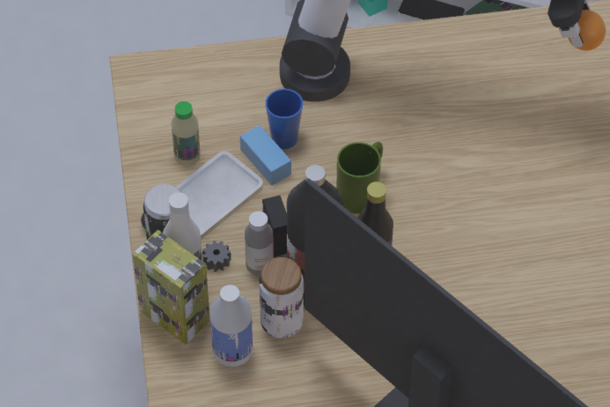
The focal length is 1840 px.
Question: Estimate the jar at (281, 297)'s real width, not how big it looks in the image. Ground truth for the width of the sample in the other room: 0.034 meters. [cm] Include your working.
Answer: Depth ≈ 290.5 cm
Edge pixels: (260, 297), (302, 297)
Apparent size = 302 − 260 = 42 px
Real size = depth × apparent size ÷ focal length = 290.5 × 42 ÷ 1840 = 6.6 cm
